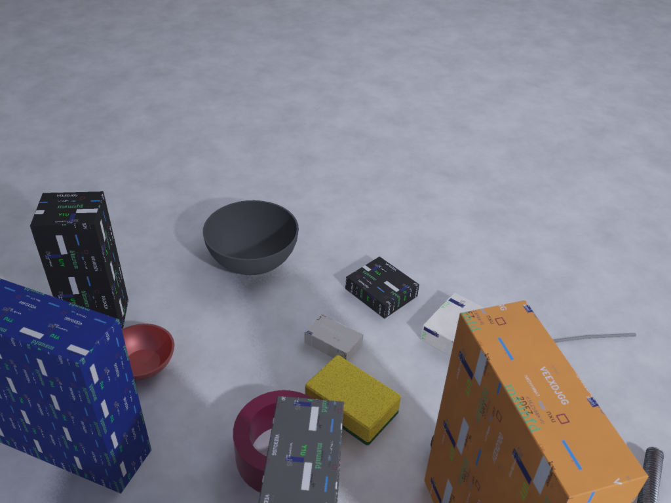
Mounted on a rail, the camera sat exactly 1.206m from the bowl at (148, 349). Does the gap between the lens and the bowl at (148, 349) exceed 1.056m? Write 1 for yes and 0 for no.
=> 1
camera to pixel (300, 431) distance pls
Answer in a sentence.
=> The distance between the lens and pixel (300, 431) is 0.754m.
